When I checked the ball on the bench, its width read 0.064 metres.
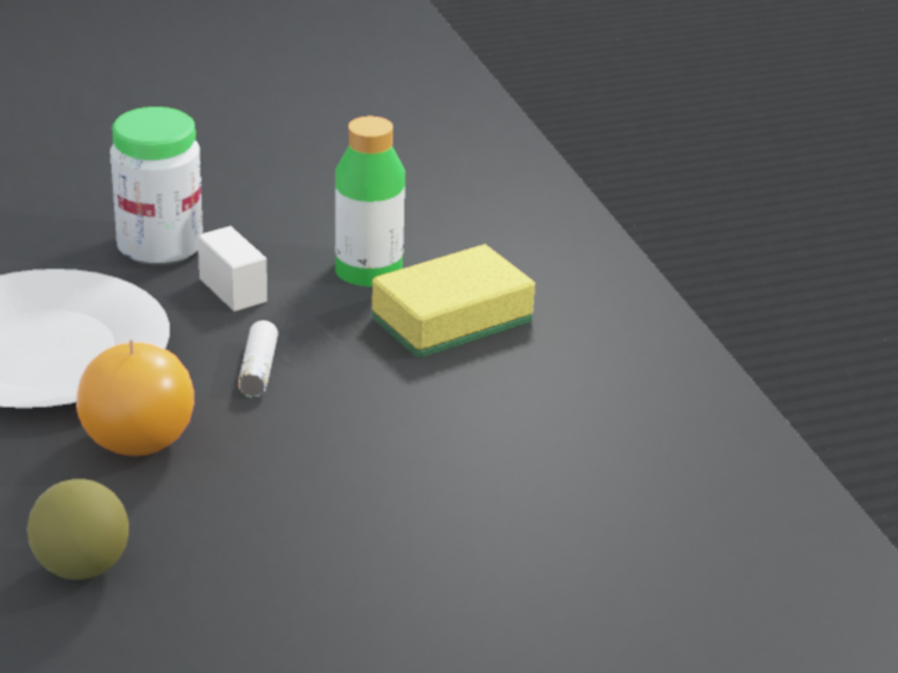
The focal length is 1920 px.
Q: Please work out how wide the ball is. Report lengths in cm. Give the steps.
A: Real size ≈ 6.4 cm (given)
There's nothing to calculate: the width is 6.4 cm.
